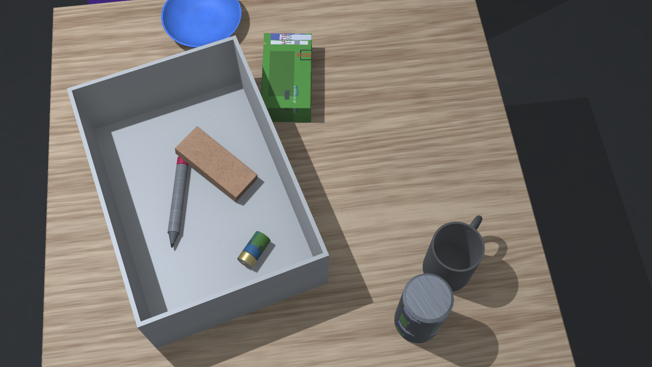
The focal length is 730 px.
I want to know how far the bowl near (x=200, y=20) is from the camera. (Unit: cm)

126.1

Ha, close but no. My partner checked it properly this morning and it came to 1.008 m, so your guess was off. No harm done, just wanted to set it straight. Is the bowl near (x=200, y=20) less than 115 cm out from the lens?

Yes.

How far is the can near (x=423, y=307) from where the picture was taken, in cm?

74.2

